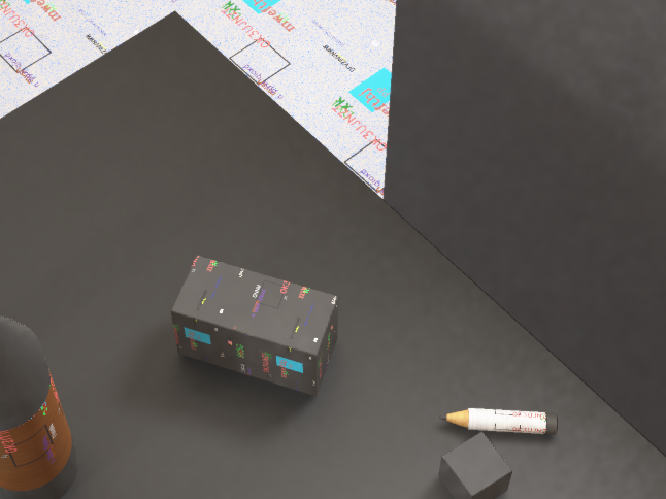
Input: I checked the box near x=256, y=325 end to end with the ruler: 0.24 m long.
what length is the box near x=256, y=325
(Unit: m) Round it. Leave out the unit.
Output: 0.24
